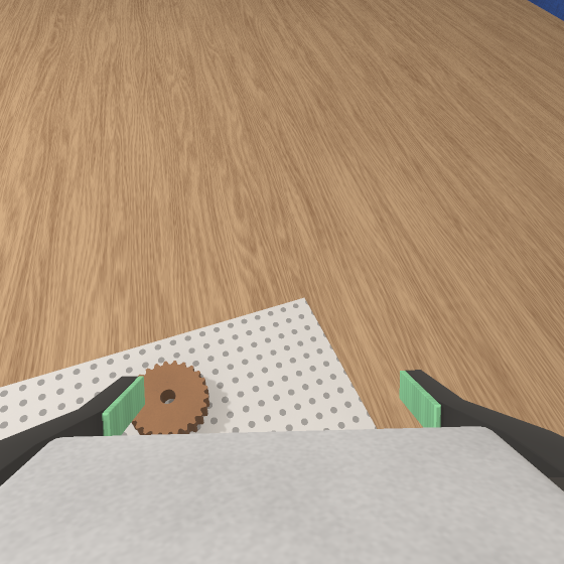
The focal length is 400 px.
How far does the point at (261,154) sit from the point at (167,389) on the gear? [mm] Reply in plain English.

I get 256 millimeters.

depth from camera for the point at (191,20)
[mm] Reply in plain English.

Roughly 598 millimeters from the viewpoint.

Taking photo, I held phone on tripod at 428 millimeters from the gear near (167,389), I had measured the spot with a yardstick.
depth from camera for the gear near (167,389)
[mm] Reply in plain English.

The depth is 428 millimeters.

